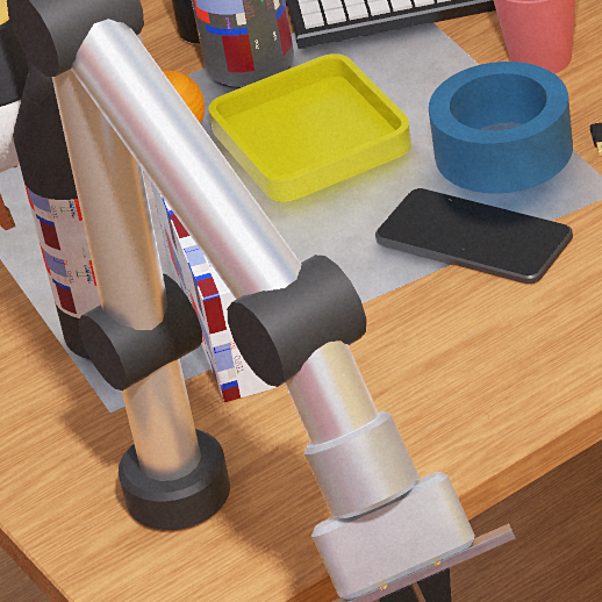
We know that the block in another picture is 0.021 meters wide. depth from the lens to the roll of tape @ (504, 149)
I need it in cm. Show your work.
Physical size: about 10.6 cm
Opposite edges: (432, 133), (569, 120)
Apparent size = sqrt((569 - 432)^2 + (133 - 120)^2) = 138 px
Focal length: about 2650 px
Depth = focal length * physical size / apparent size = 2650 * 10.6 / 138 = 203.6 cm
